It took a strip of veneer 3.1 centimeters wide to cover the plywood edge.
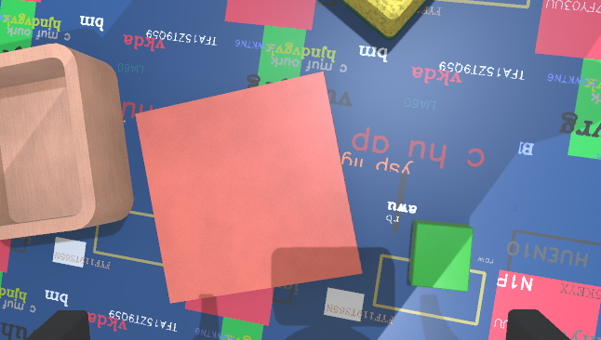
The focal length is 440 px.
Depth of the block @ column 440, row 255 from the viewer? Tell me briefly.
Estimated at 20.2 centimeters.
